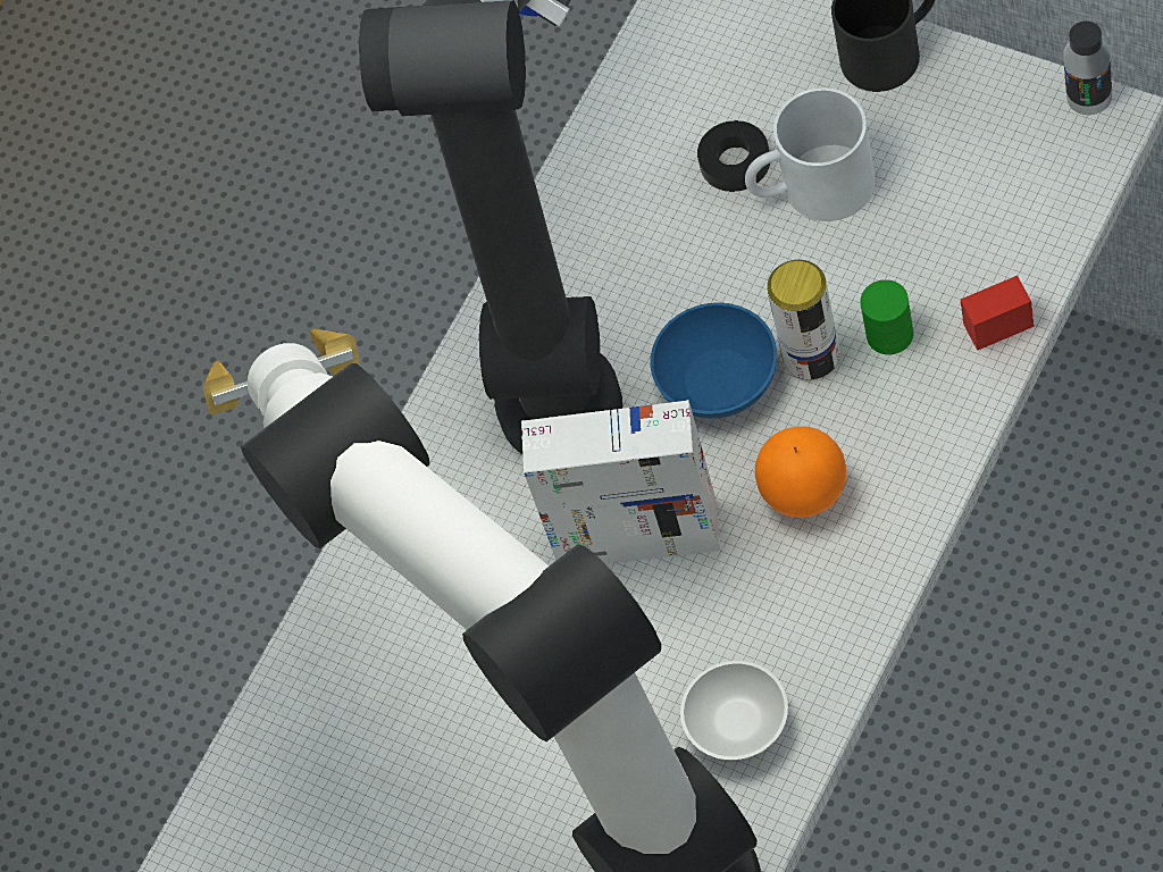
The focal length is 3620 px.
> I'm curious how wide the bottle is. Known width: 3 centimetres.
3 centimetres.
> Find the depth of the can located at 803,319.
232 centimetres.
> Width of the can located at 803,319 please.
4 centimetres.
